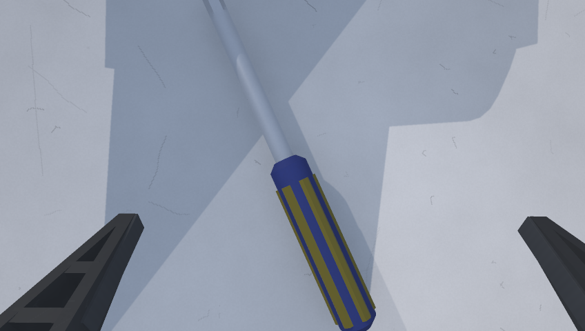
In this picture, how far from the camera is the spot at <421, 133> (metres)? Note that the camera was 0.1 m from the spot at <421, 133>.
0.1
